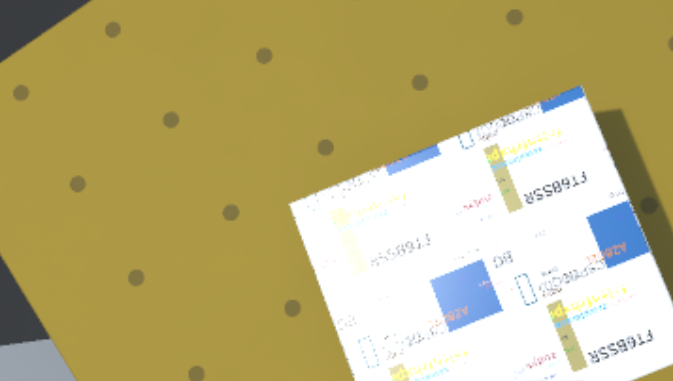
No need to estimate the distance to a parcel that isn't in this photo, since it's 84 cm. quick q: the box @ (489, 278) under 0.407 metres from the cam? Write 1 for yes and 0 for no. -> 1
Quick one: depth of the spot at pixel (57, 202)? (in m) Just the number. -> 0.41
